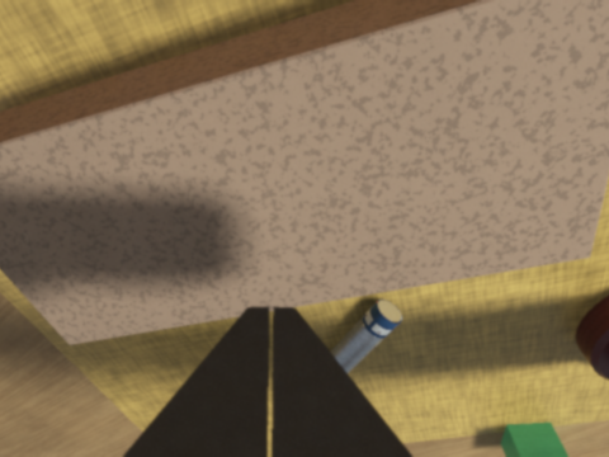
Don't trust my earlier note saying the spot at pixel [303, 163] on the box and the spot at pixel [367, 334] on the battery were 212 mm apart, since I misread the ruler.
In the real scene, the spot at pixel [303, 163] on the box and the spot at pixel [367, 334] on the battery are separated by 153 mm, point to point.
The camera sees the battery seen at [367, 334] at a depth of 257 mm.
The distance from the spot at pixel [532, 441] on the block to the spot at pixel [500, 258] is 262 mm.
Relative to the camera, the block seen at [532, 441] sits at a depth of 344 mm.
